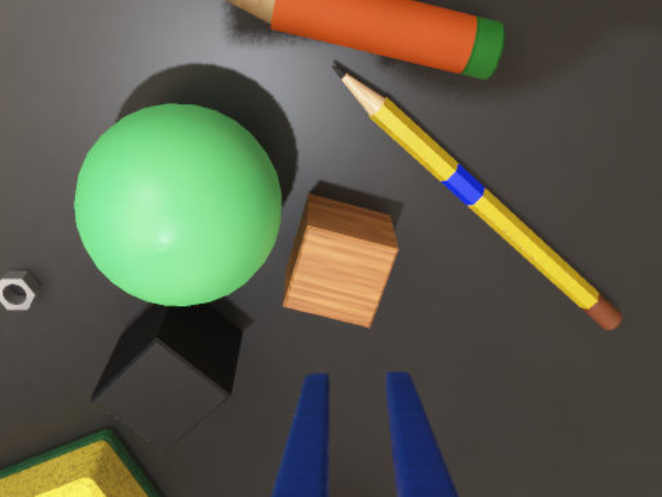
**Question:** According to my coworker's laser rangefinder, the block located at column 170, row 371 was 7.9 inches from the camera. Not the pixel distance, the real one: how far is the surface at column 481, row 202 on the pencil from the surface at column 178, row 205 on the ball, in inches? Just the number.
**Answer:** 3.7

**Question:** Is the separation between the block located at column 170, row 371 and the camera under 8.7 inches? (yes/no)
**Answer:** Yes

